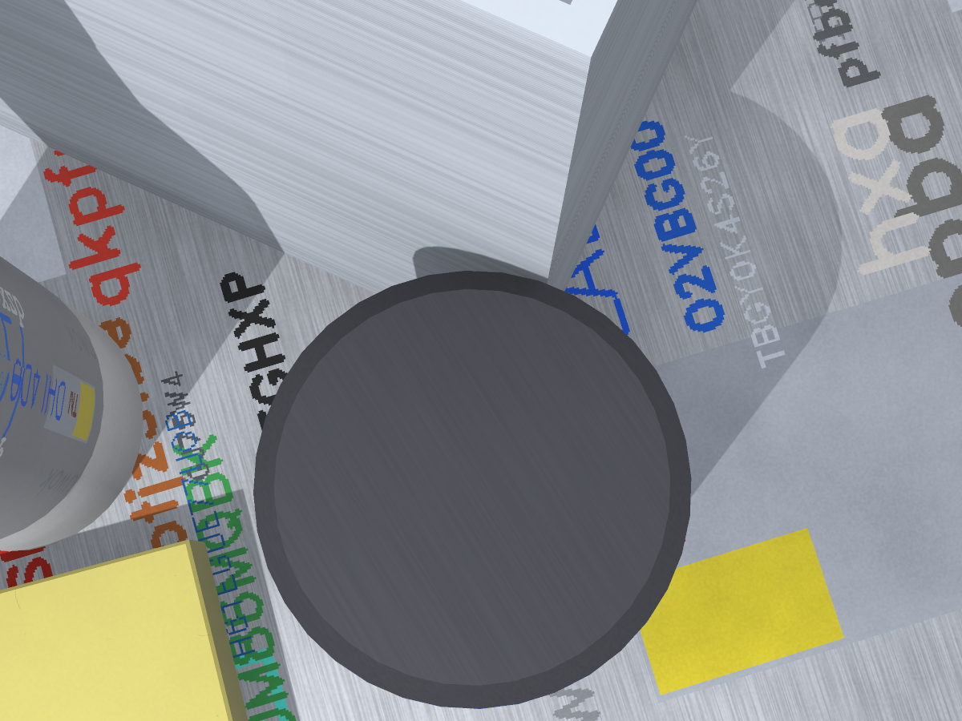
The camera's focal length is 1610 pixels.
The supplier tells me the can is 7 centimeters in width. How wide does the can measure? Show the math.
True size = 7.0 cm (as stated)
There's nothing to calculate: the width is 7.0 cm.
